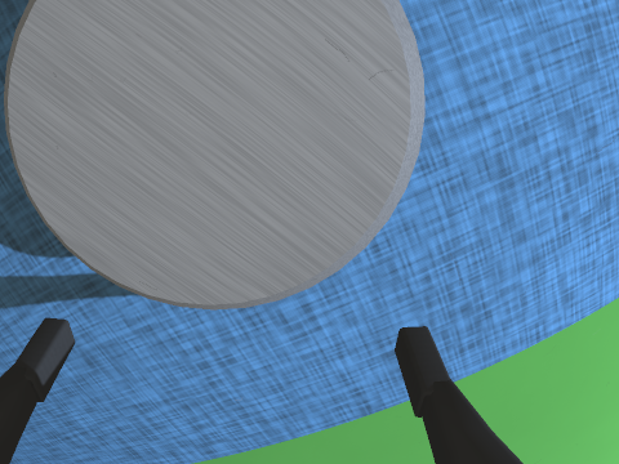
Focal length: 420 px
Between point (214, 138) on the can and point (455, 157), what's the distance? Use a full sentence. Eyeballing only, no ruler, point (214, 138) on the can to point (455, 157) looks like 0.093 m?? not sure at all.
The vector from point (214, 138) on the can to point (455, 157) has a length of 0.07 m.
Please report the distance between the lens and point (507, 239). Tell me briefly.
The z-distance from the camera to point (507, 239) is 0.122 m.
